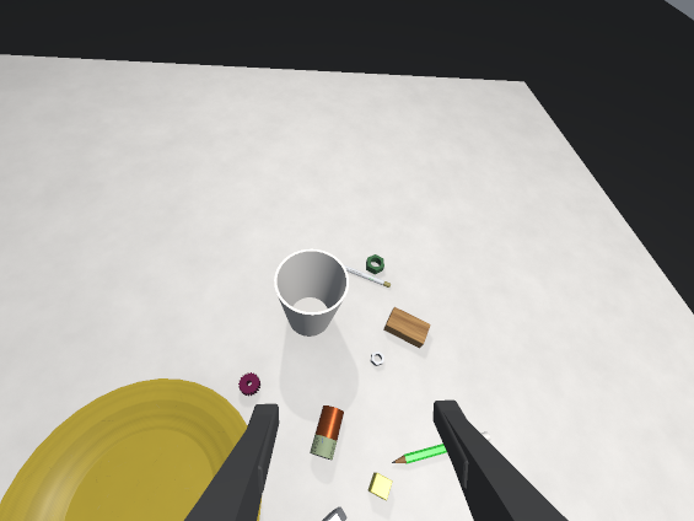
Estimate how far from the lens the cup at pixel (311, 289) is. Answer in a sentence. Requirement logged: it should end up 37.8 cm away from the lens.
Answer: The distance from the camera to the cup at pixel (311, 289) is 45.5 cm.
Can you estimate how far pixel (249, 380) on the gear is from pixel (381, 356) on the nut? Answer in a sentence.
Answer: The straight-line distance between pixel (381, 356) on the nut and pixel (249, 380) on the gear is 16.7 cm.
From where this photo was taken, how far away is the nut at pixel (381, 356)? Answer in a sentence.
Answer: The scene depth at the nut at pixel (381, 356) is 43.5 cm.
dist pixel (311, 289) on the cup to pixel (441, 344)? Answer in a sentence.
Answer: Between pixel (311, 289) on the cup and pixel (441, 344), the distance is 19.7 cm.
